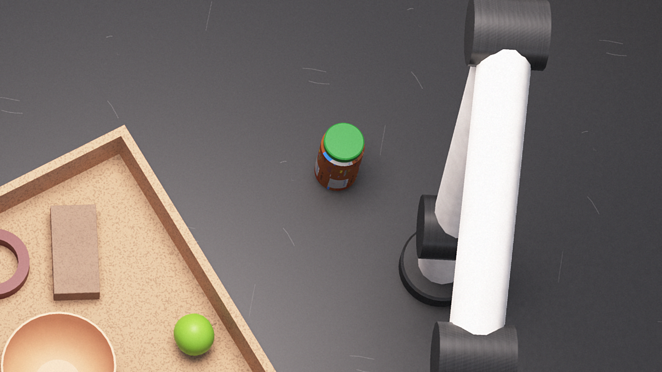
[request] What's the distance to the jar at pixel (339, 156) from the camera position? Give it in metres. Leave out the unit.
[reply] 4.52
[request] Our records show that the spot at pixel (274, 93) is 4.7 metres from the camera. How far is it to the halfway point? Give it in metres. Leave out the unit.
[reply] 2.35
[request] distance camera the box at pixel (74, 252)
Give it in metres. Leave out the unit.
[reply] 4.52
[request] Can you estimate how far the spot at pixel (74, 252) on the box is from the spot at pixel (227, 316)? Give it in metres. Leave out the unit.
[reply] 0.26
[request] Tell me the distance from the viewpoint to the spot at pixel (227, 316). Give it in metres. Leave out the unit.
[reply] 4.49
